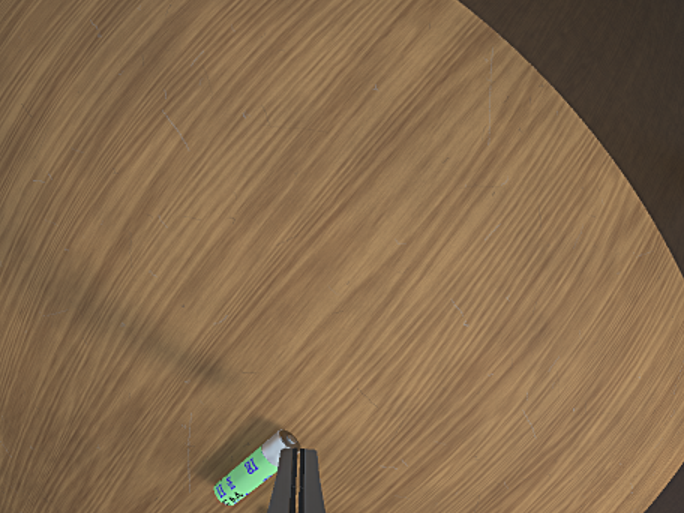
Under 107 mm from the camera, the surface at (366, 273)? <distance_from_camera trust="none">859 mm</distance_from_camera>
no
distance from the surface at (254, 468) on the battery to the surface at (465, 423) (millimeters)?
106 mm
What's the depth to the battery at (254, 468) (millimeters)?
150 mm
